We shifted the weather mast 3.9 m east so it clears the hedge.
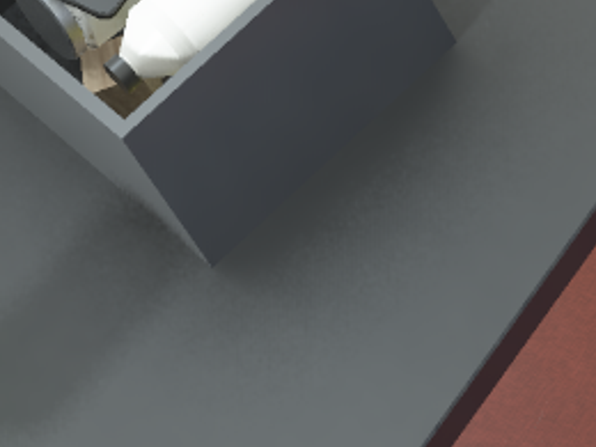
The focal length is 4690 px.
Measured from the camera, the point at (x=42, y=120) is 3.76 m away.
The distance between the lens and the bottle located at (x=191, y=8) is 3.57 m.
